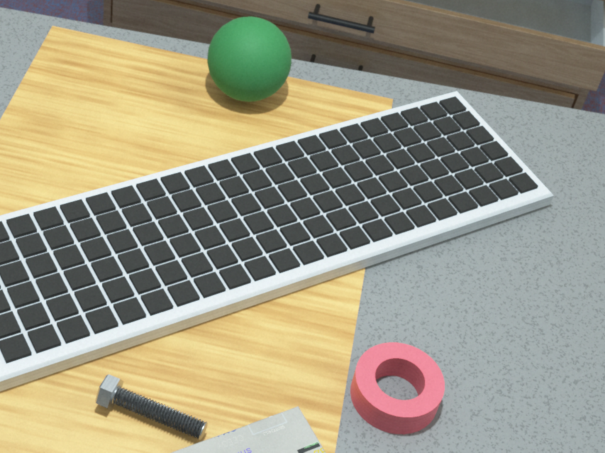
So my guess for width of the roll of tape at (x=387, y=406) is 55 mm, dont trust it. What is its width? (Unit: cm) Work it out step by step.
Depth ≈ 69.2 cm
Edge pixels: (354, 374), (439, 402)
Size in the image = sqrt((439 - 354)^2 + (402 - 374)^2) = 89 px
Focal length ≈ 1110 px
True size = depth * size in the image / focal length = 69.2 * 89 / 1110 = 5.5 cm
